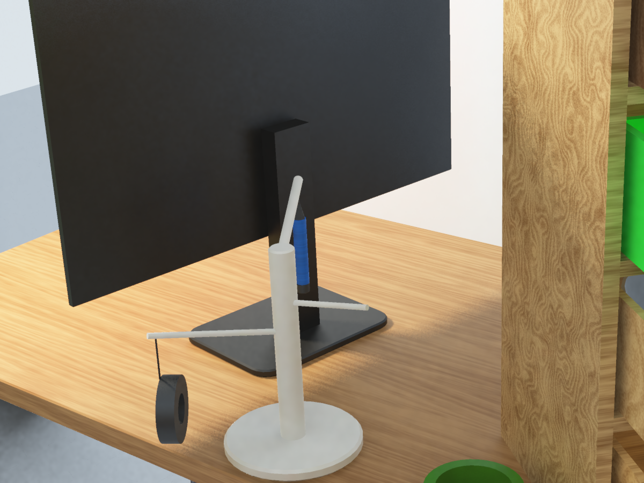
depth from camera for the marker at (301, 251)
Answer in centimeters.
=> 144.7 cm
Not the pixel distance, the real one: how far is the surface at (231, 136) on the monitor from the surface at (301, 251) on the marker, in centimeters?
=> 16.6 cm
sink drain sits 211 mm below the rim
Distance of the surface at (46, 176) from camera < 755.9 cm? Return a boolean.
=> true
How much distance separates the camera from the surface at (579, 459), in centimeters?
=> 114.7 cm
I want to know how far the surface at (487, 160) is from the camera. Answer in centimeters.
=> 184.6 cm
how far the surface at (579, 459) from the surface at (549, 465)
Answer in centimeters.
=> 8.9 cm
